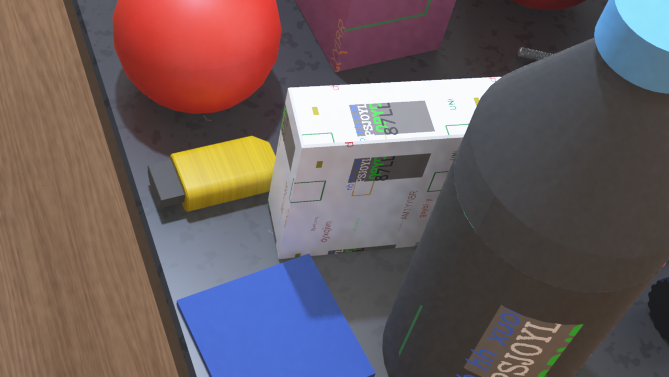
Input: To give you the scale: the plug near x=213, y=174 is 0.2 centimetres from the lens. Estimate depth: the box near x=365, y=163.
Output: around 34.9 centimetres
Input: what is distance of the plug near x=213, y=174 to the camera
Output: About 39.4 centimetres, going by the photo. Is 0.2 centimetres a typo?
